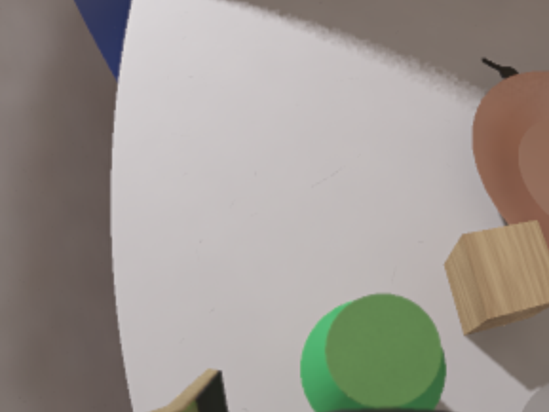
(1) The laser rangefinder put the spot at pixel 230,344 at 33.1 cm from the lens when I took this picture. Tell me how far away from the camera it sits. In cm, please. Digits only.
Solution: 33.1
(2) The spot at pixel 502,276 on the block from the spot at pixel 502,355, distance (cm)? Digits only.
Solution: 8.5
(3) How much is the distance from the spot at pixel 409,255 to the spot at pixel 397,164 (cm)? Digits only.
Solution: 9.6
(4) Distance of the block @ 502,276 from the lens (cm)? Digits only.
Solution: 25.2
